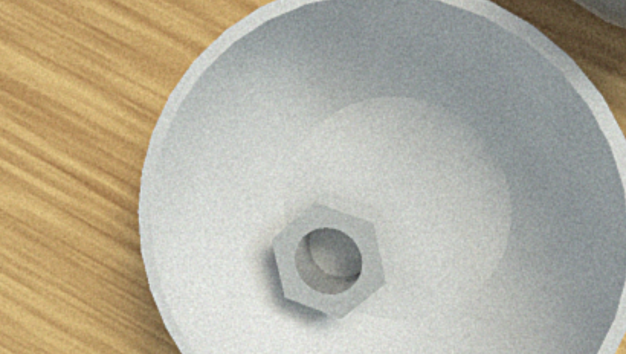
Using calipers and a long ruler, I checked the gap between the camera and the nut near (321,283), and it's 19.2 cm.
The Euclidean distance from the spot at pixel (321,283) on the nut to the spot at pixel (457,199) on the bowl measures 3.9 cm.
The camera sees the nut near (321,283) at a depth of 19.2 cm.
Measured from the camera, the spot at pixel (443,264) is 19.3 cm away.
